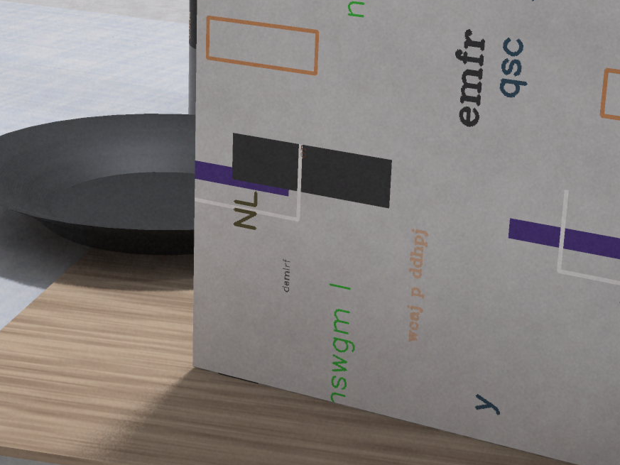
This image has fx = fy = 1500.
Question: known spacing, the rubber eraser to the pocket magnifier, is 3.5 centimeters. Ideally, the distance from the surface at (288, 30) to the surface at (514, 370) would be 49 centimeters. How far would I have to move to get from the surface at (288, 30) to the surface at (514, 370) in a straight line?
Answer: 10.4 centimeters

